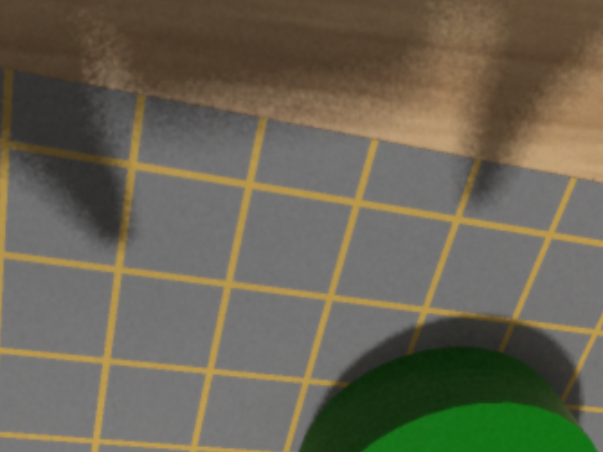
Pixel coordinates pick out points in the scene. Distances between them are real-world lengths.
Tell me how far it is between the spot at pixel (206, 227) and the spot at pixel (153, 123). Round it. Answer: 2 cm.
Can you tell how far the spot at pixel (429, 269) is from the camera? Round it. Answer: 14 cm.
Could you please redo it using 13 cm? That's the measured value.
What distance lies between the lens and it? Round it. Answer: 13 cm.
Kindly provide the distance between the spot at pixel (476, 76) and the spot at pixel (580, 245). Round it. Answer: 4 cm.
